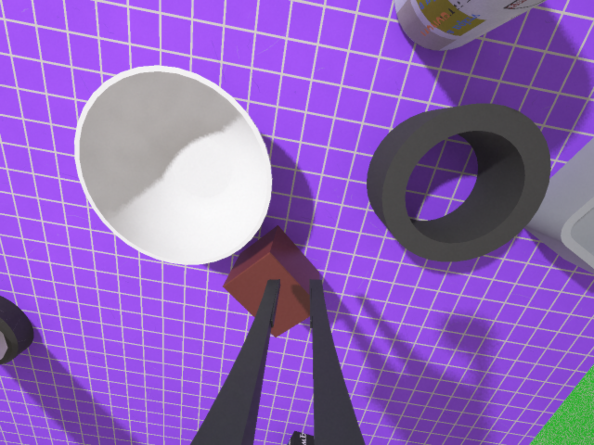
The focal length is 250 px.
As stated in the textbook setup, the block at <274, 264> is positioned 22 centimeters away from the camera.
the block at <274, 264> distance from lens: 22 centimeters
